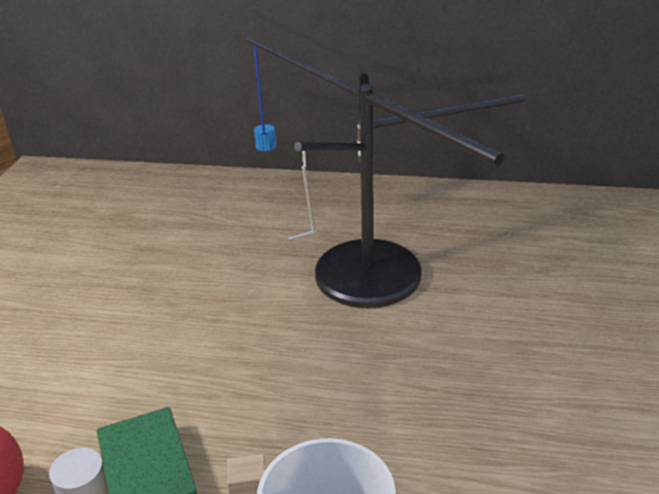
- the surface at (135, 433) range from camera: 66.4 centimetres.
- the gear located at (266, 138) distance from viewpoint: 82.8 centimetres.
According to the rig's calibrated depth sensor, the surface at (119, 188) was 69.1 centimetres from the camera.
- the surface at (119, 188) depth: 69.1 centimetres.
